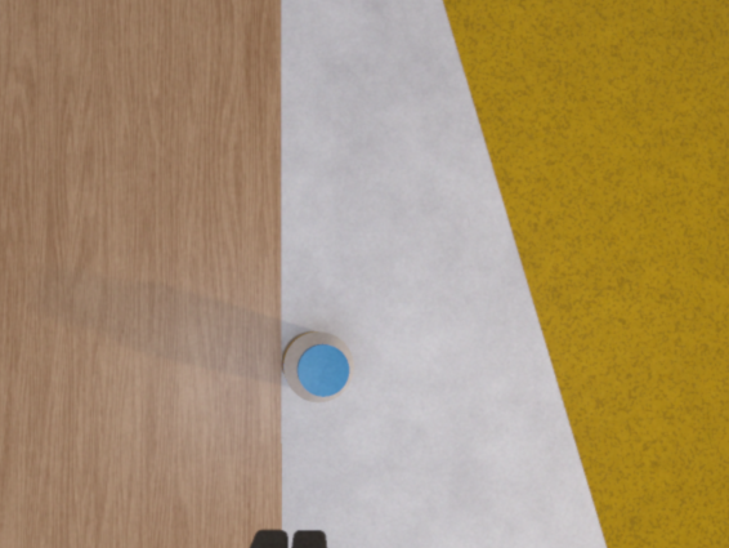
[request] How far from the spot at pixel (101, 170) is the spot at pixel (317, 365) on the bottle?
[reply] Somewhere around 8.7 inches.
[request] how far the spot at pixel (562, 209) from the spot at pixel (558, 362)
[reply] About 13.6 inches, straight-line.
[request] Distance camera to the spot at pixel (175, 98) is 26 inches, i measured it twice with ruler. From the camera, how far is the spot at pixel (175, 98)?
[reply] That's 26 inches.
